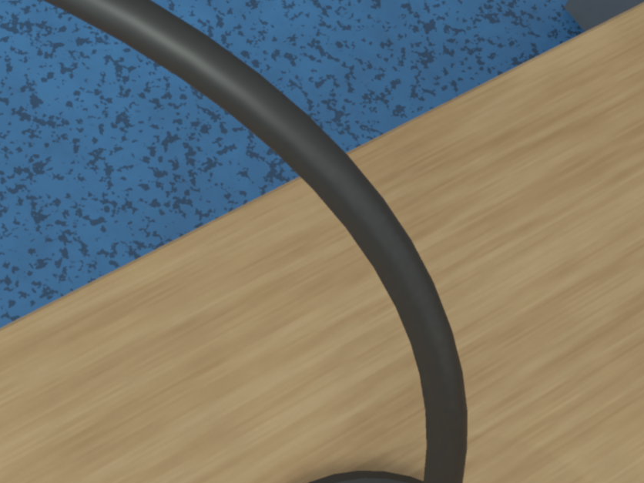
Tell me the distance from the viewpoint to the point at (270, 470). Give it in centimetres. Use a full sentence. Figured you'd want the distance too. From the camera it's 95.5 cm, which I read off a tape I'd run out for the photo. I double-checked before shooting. The camera sees the point at (270, 470) at a depth of 95.5 cm.
